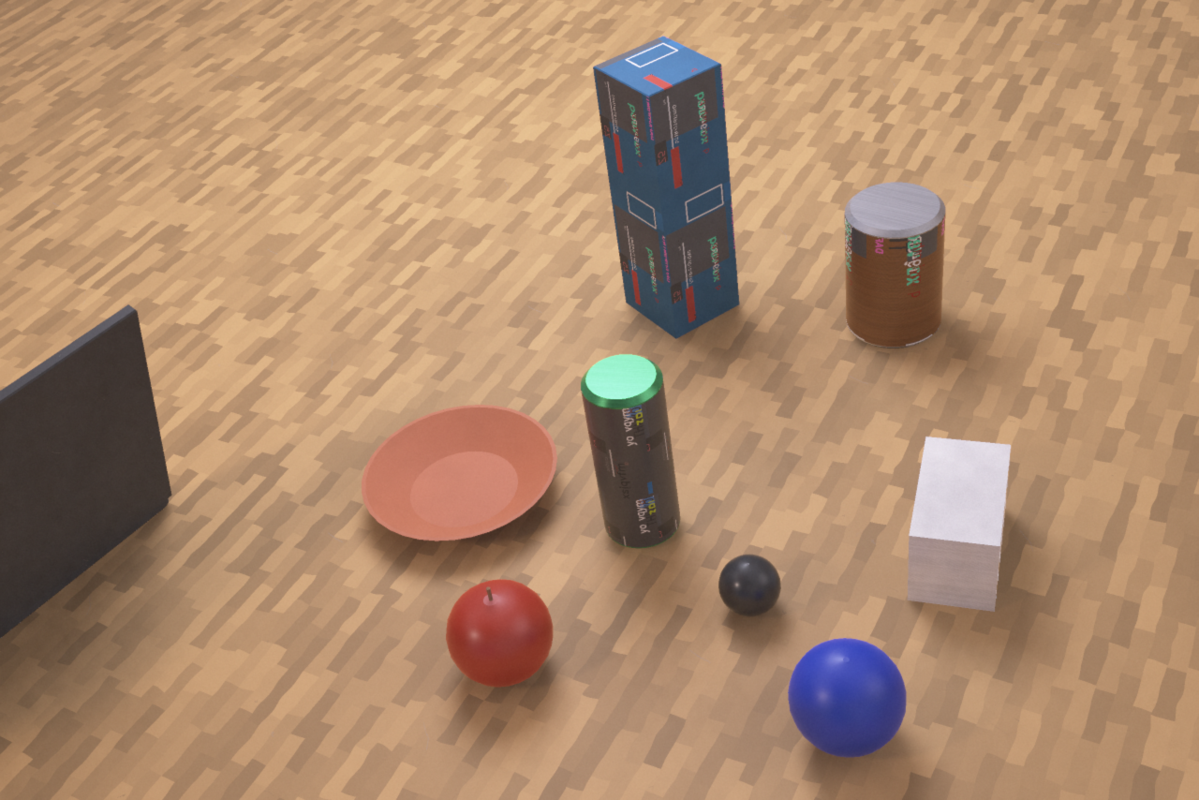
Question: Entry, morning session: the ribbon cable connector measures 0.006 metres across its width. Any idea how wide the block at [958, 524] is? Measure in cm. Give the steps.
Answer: Distance ≈ 84.6 cm
Edges: (912, 518), (1003, 528)
Size in pixels = sqrt((1003 - 912)^2 + (528 - 518)^2) = 92 px
Focal length ≈ 1380 px
Physical size = distance * size in pixels / focal length = 84.6 * 92 / 1380 = 5.6 cm
